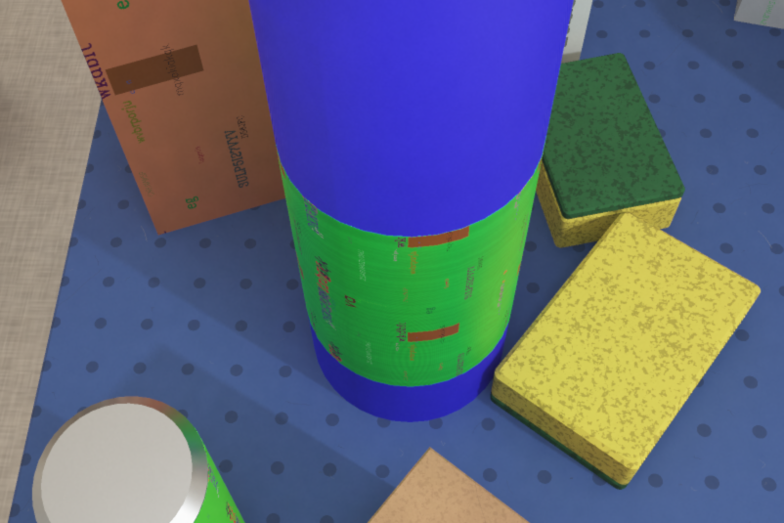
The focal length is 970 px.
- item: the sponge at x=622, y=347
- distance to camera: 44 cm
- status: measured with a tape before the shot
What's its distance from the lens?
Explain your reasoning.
Depth ≈ 44.0 cm (from the question)
There's nothing to calculate: the depth is 44.0 cm.
